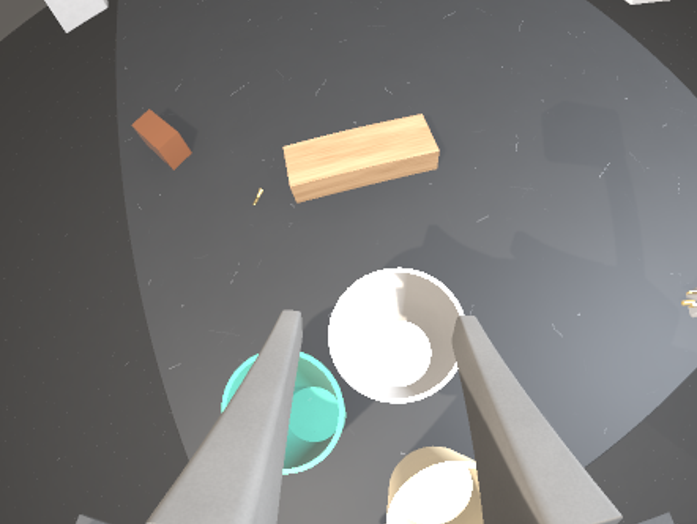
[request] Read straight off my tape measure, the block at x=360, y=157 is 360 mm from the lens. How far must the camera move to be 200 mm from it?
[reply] 160 mm
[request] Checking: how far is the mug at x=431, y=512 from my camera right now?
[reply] approx. 258 mm
